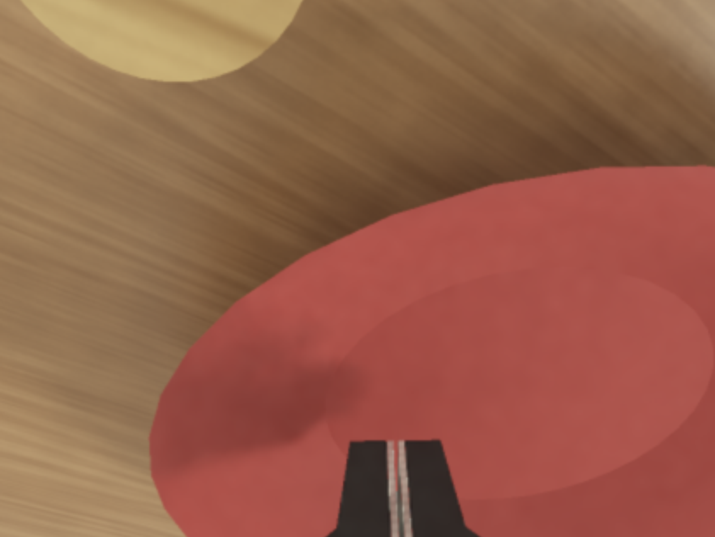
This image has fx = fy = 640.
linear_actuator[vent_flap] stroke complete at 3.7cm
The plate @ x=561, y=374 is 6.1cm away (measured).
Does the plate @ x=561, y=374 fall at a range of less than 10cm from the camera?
Yes
